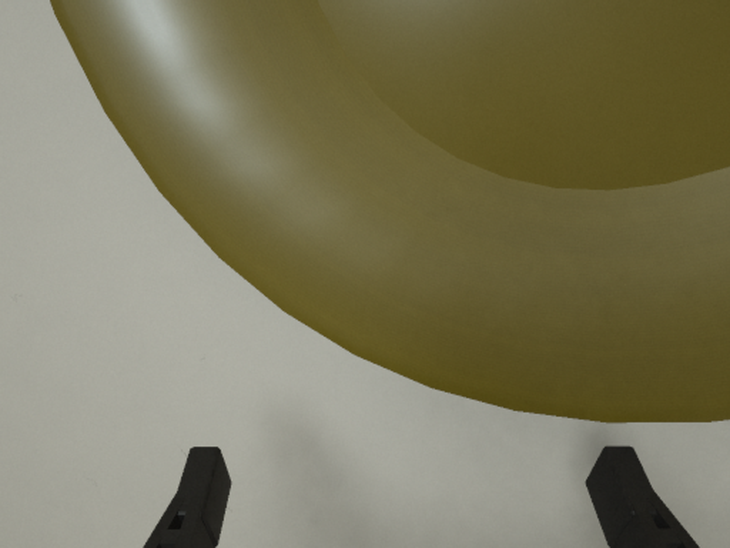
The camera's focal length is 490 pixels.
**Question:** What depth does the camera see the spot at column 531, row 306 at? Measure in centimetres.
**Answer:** 10.7cm

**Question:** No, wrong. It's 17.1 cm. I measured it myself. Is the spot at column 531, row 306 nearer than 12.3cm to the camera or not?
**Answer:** Nope

